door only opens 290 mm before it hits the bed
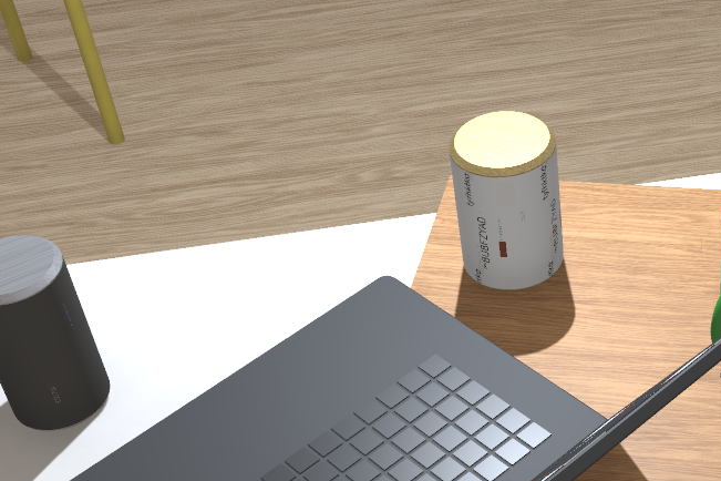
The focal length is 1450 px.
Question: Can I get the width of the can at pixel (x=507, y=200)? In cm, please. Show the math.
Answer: Distance from the camera ~ 100.8 cm
Edge pixels: (457, 207), (558, 194)
Apparent size = sqrt((558 - 457)**2 + (207 - 194)**2) = 102 px
True size = distance from the camera * apparent size / focal length = 100.8 * 102 / 1450 = 7.1 cm
